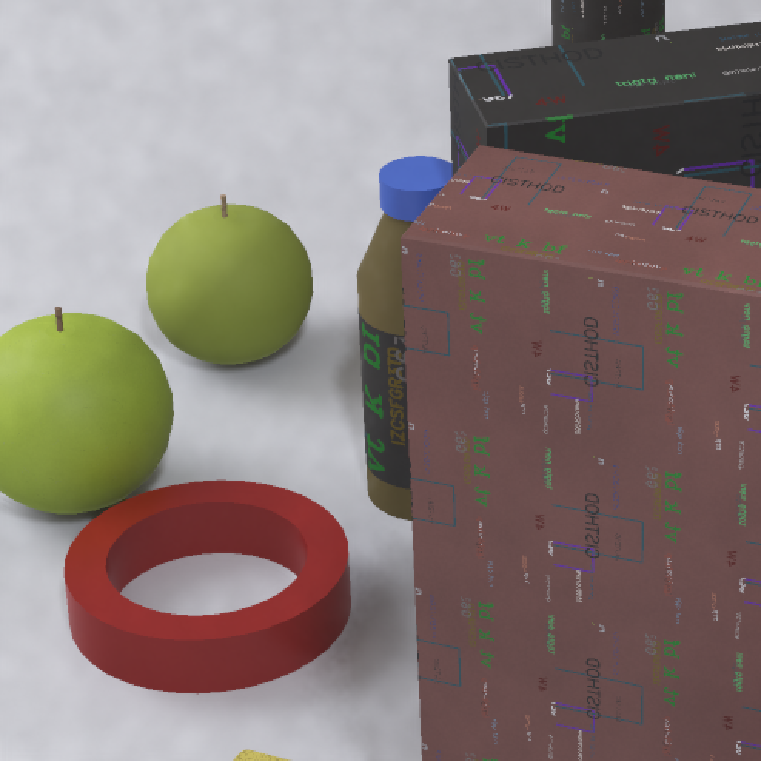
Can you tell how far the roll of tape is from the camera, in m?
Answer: The roll of tape sits about 1.109 metres away.
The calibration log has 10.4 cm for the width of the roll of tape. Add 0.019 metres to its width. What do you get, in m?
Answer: Going by the figure you gave, it's 0.123 metres.
